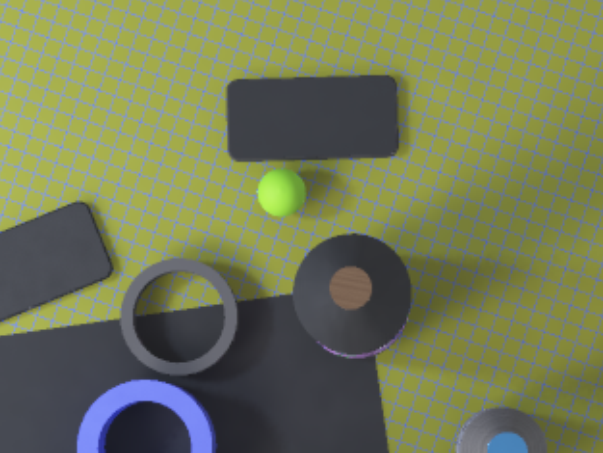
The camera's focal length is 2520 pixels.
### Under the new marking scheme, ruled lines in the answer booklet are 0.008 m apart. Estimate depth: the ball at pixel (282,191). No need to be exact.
About 2.1 m.

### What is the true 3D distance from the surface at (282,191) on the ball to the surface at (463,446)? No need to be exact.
About 0.3 m.

